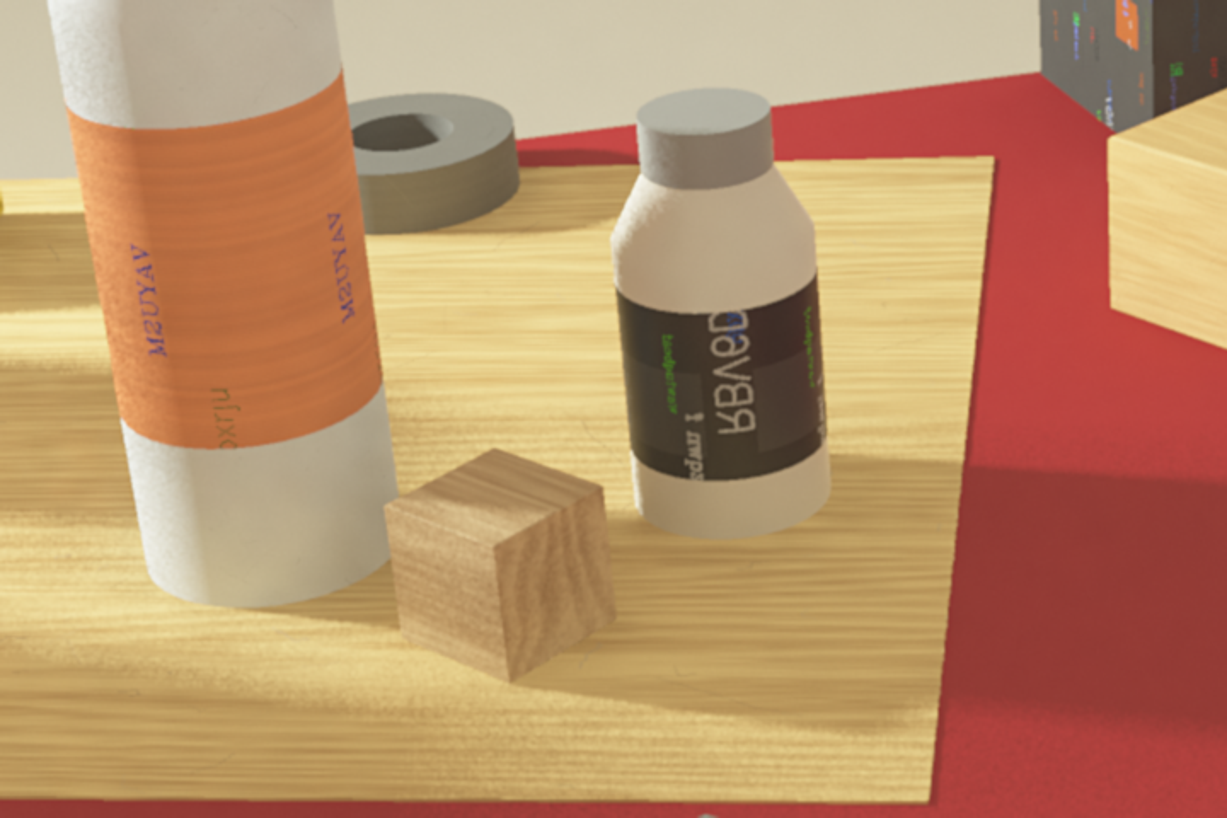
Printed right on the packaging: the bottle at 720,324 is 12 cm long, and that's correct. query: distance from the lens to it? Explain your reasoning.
Real size = 12.0 cm, as given
Edges: (702, 90), (734, 537)
Size in pixels = √((734 - 702)² + (537 - 90)²) = 448 px
Focal length ≈ 3010 px
Distance from the camera = focal length · real size / size in pixels = 3010 · 12.0 / 448 = 80.6 cm
